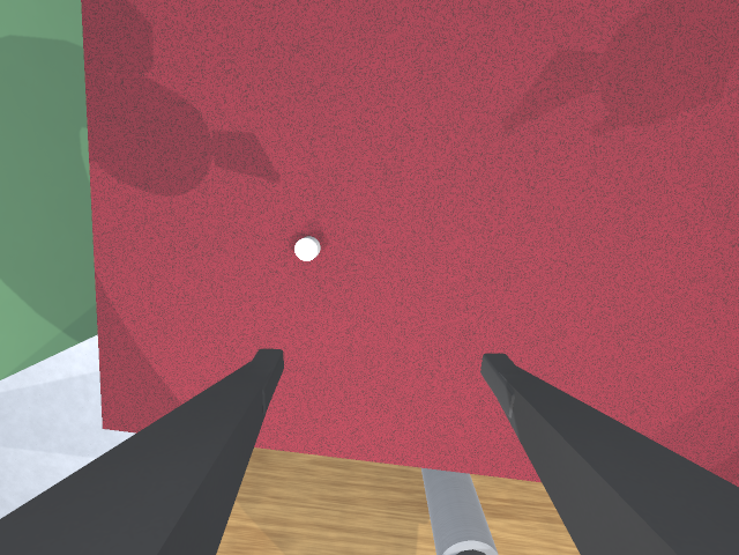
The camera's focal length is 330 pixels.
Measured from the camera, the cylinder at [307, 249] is 38.4 centimetres away.
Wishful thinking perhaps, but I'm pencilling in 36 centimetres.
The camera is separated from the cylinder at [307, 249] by 38.4 centimetres.
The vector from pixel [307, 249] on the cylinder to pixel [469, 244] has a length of 19.4 centimetres.
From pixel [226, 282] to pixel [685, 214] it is 55.8 centimetres.
